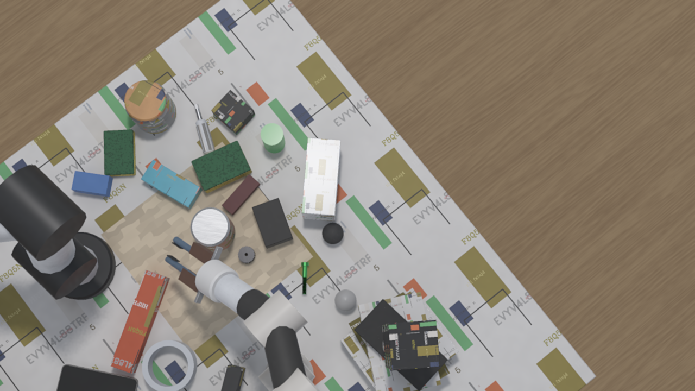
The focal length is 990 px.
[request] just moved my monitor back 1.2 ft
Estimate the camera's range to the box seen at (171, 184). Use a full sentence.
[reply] The range from the camera to the box seen at (171, 184) is 6.3 ft.
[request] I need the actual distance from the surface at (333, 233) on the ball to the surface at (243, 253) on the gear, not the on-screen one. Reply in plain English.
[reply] Straight-line distance, the surface at (333, 233) on the ball to the surface at (243, 253) on the gear: 0.6 ft.
